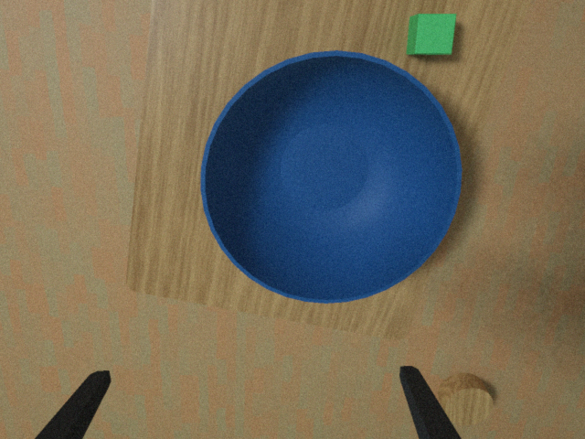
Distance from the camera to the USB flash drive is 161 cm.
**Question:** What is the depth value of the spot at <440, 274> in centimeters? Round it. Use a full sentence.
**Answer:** Seen from the camera, the spot at <440, 274> lies at a depth of 38 cm.

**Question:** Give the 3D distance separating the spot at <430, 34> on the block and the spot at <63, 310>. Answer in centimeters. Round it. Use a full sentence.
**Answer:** The vector from the spot at <430, 34> on the block to the spot at <63, 310> has a length of 38 cm.

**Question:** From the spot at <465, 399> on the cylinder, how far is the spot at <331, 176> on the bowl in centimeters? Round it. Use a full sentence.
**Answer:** The spot at <465, 399> on the cylinder and the spot at <331, 176> on the bowl are 25 cm apart.

